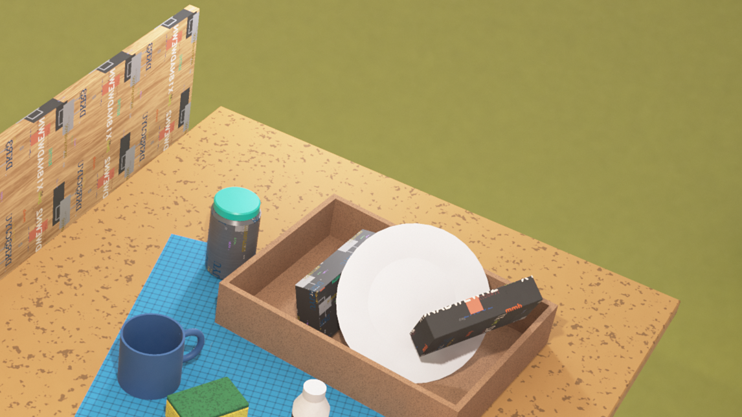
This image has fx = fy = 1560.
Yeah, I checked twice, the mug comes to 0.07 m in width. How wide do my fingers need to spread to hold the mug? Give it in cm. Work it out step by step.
Actual size = 7.0 cm, as given
Answer: 7.0 cm
